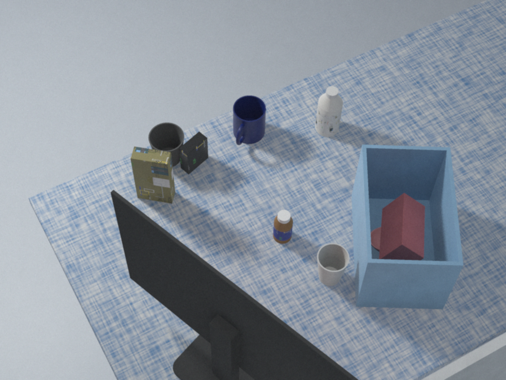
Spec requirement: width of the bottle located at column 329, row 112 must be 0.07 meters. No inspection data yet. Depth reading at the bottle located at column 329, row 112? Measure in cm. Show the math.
Actual size ≈ 6.1 cm
Endpoints: (317, 109), (341, 113)
Apparent size = sqrt((341 - 317)^2 + (113 - 109)^2) = 24 px
Focal length ≈ 890 px
Depth = focal length * actual size / apparent size = 890 * 6.1 / 24 = 226.2 cm
